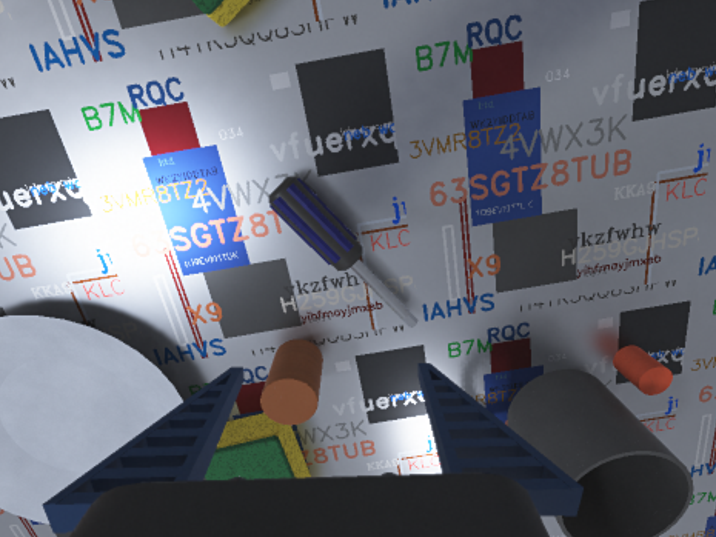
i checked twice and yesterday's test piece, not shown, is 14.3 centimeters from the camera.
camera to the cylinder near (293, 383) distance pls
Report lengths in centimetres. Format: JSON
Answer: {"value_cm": 25.6}
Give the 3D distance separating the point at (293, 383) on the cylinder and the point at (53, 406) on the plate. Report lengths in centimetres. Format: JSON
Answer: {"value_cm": 21.6}
